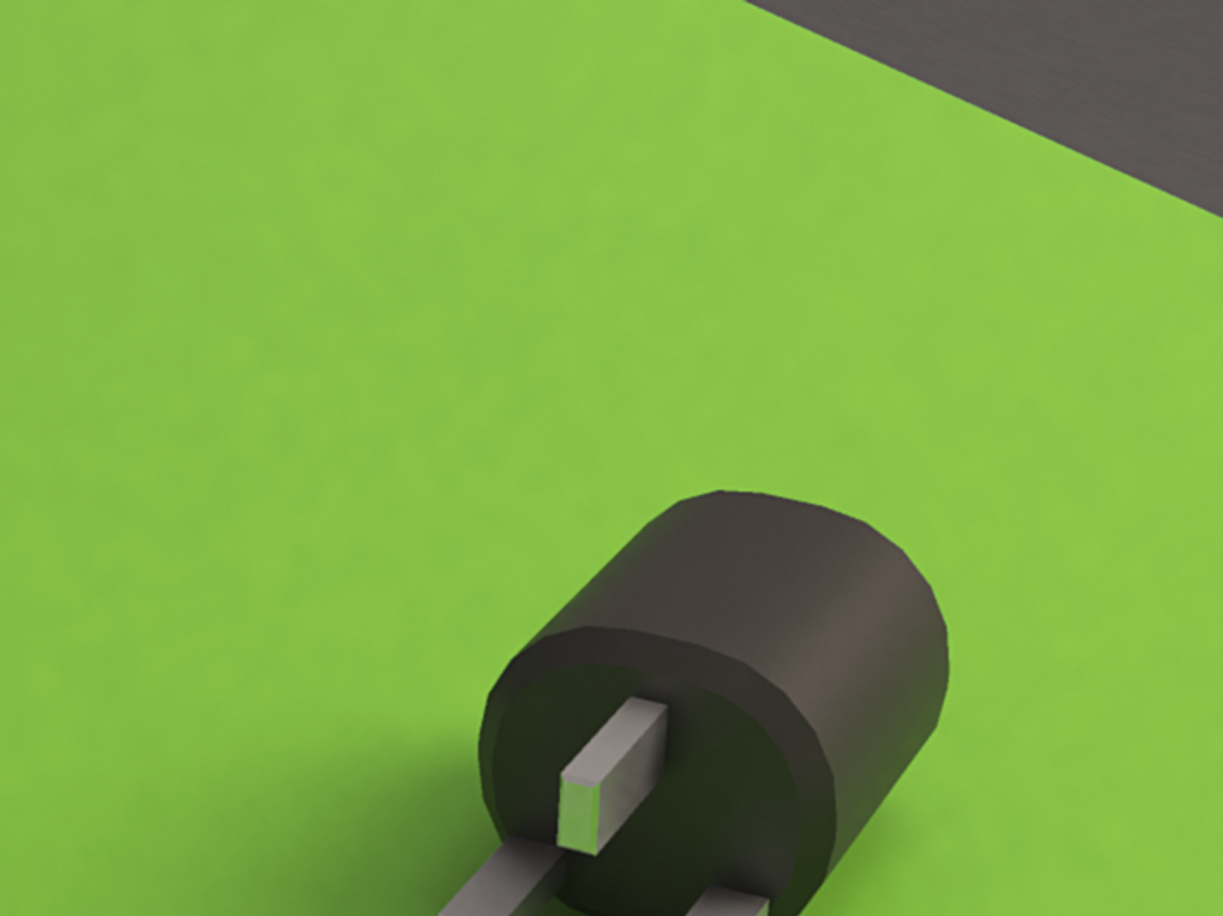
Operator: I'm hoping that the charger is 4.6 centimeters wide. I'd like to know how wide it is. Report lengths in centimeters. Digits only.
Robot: 3.8
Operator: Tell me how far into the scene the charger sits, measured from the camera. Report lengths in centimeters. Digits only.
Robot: 37.2
